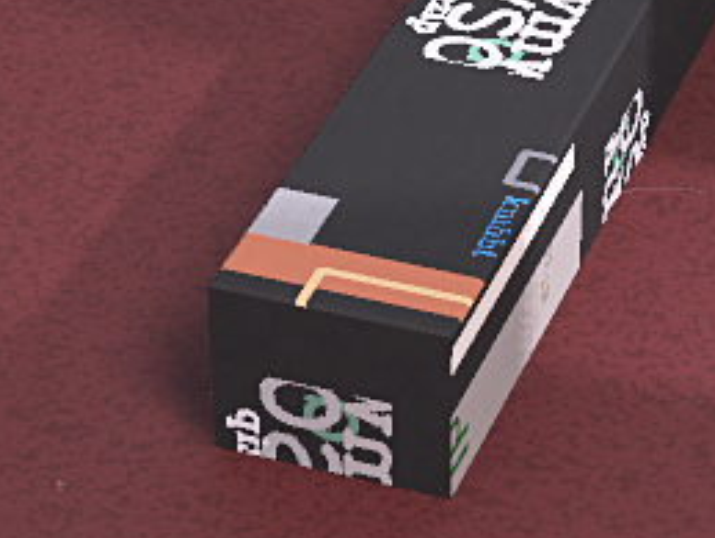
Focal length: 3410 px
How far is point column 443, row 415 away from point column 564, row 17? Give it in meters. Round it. 0.11 metres.
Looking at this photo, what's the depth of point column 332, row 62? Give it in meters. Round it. 0.72 metres.
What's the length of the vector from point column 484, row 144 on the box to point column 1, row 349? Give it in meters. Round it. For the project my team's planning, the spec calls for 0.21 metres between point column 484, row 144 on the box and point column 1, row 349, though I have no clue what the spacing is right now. 0.1 metres.
